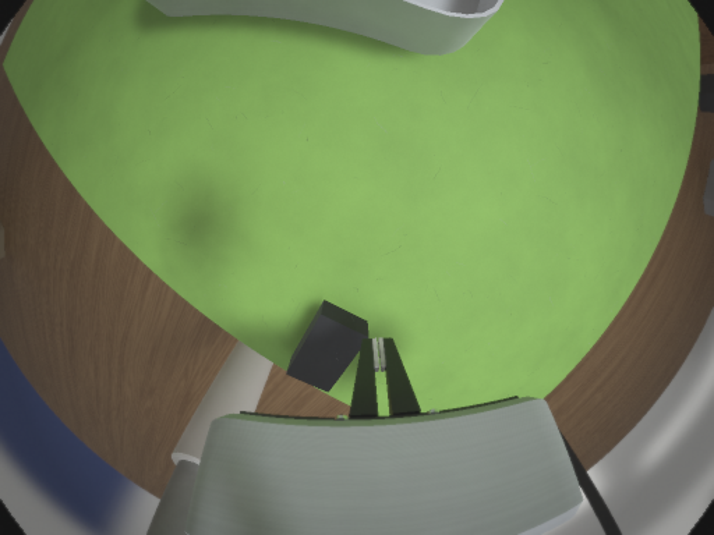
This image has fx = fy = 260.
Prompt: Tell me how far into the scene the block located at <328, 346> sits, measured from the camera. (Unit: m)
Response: Depth: 0.164m.

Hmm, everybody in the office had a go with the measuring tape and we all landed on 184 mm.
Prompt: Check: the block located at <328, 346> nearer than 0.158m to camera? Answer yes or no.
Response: No.

